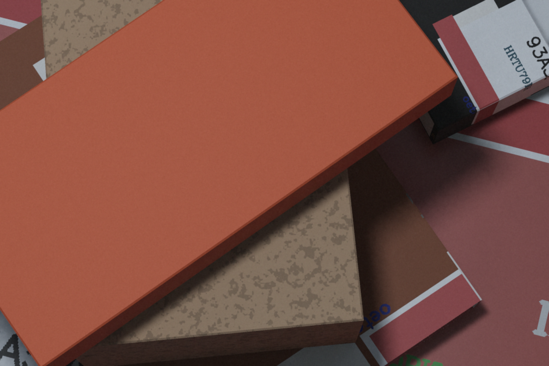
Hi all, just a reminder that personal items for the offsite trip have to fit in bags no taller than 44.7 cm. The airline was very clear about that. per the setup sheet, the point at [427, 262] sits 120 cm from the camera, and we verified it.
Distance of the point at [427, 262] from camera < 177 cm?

yes

